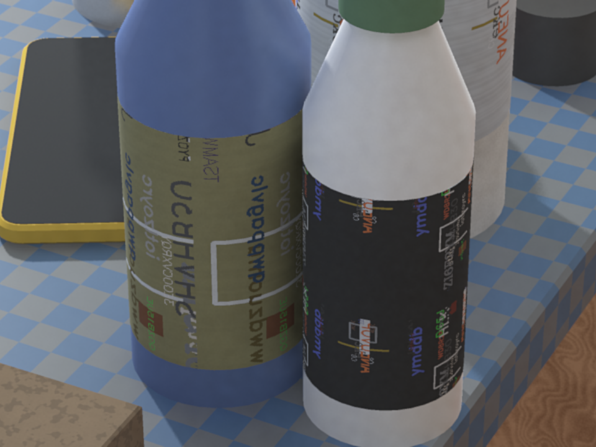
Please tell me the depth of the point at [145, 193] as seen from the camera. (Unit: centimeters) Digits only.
65
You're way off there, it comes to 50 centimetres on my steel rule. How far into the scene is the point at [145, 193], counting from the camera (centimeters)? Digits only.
50
